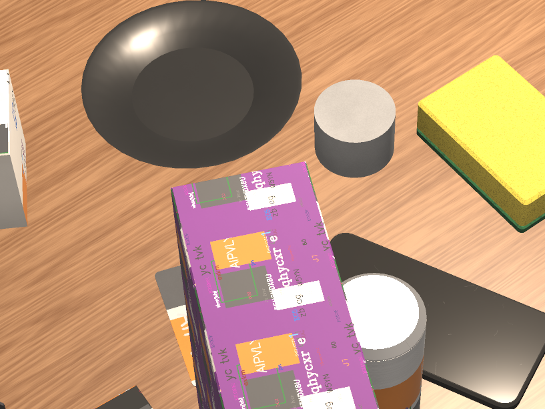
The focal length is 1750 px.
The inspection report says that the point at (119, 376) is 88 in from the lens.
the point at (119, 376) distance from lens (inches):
88
